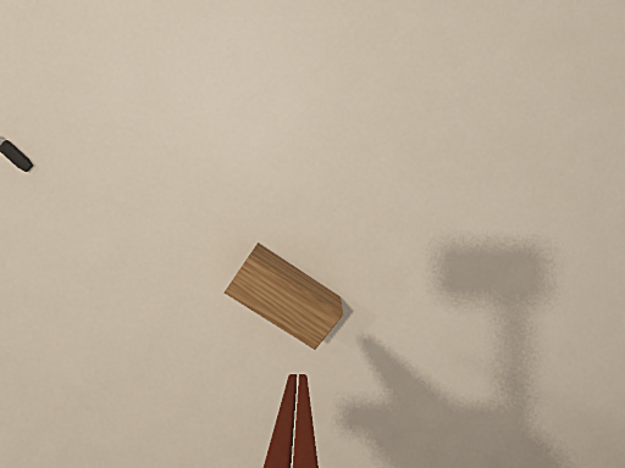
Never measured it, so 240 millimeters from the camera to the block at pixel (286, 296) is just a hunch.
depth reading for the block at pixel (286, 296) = 260 millimeters
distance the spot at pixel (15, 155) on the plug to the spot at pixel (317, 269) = 263 millimeters
